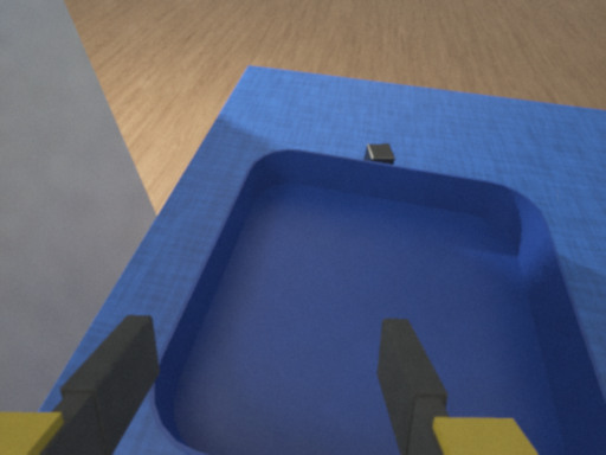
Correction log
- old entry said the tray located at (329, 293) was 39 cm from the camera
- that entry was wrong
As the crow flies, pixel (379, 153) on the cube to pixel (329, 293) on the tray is 17.2 cm.
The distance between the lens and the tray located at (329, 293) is 28.2 cm.
